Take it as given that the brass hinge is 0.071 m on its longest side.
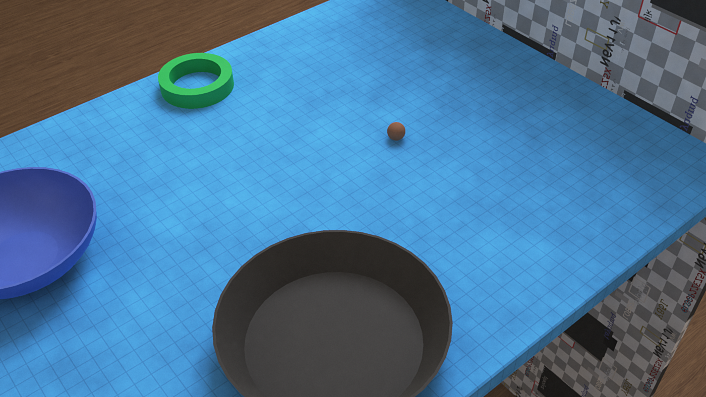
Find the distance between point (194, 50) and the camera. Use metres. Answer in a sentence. In camera coordinates, point (194, 50) has a depth of 2.758 m.
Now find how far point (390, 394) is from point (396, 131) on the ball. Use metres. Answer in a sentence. Measured point to point, point (396, 131) on the ball and point (390, 394) are 0.387 m apart.
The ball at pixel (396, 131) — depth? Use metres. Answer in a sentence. The distance between the lens and the ball at pixel (396, 131) is 0.996 m.
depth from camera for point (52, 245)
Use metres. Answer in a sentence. The depth of point (52, 245) is 0.88 m.
